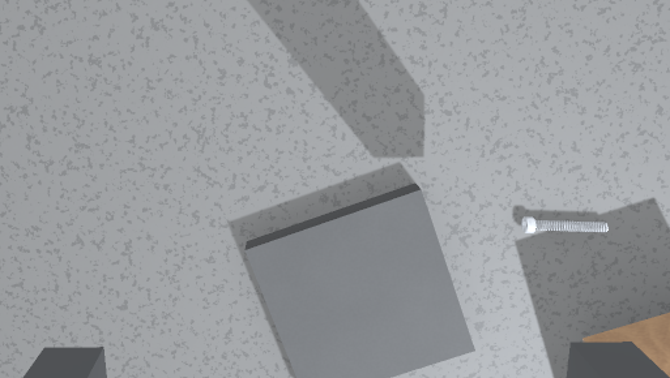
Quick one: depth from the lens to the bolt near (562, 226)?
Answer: 168mm
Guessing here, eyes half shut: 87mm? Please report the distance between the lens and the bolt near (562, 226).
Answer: 168mm
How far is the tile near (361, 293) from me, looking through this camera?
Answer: 164mm
